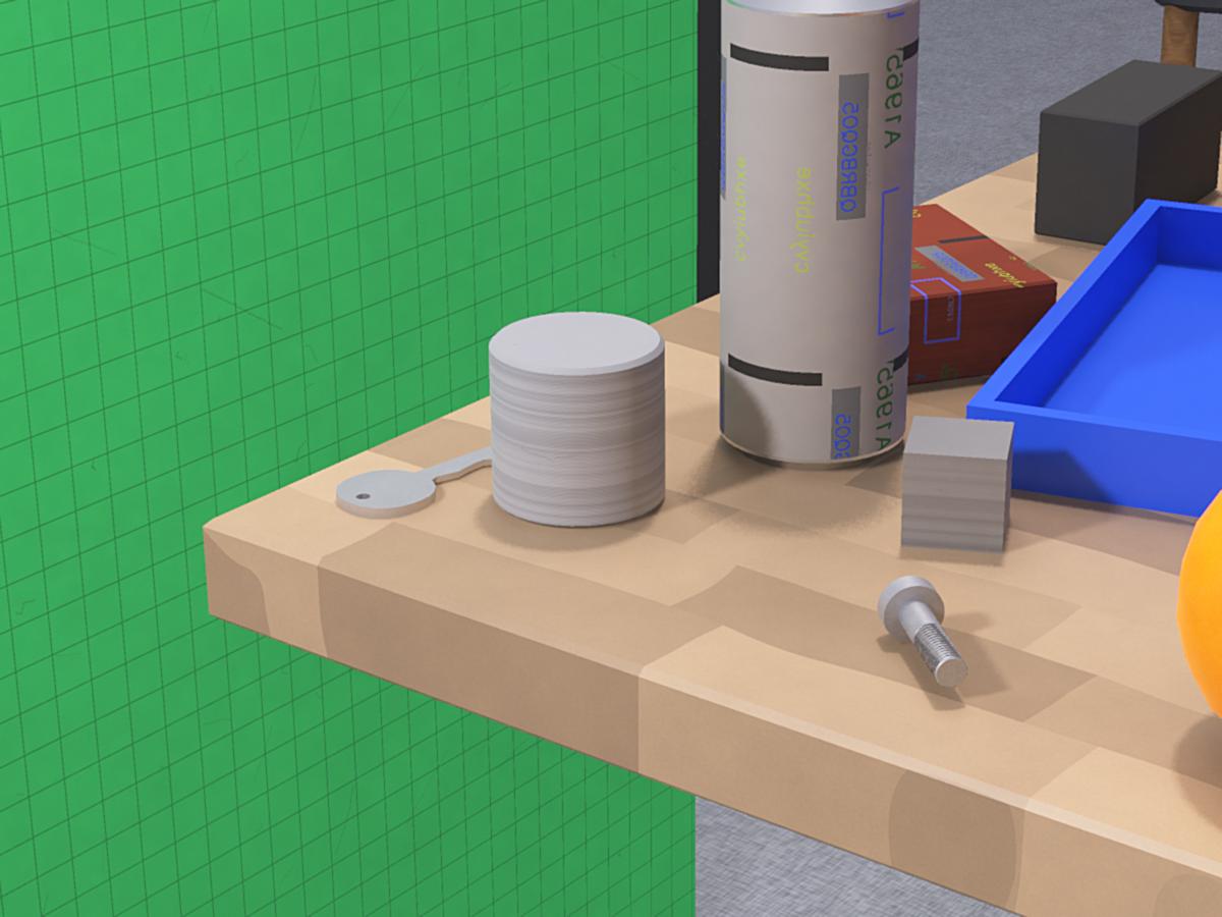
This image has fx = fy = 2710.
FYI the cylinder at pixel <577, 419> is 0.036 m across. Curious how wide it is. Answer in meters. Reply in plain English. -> 0.036 m
